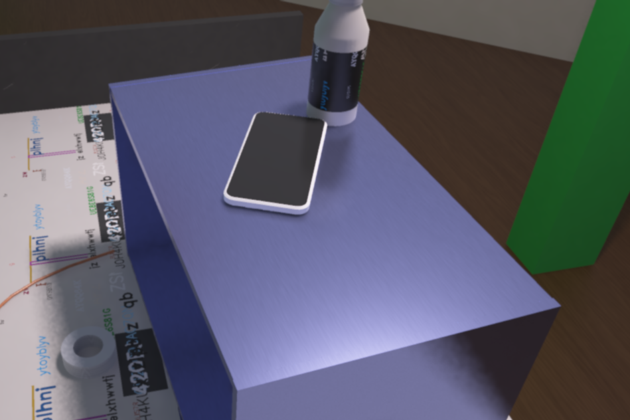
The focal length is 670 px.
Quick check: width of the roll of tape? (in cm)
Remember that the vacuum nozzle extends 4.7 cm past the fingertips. 5.5 cm.
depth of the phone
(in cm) 58.5 cm.
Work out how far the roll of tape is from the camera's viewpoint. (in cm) 70.2 cm.
